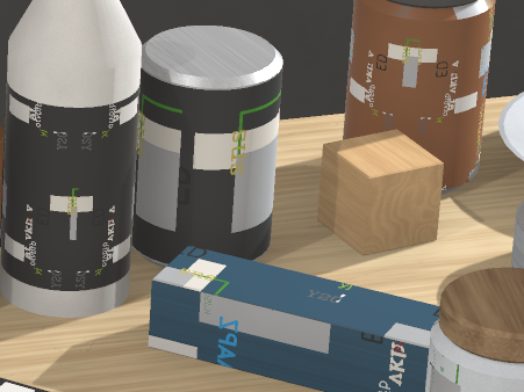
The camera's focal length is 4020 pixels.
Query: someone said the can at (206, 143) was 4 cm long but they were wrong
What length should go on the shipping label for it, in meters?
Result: 0.11 m
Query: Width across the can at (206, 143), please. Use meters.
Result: 0.07 m
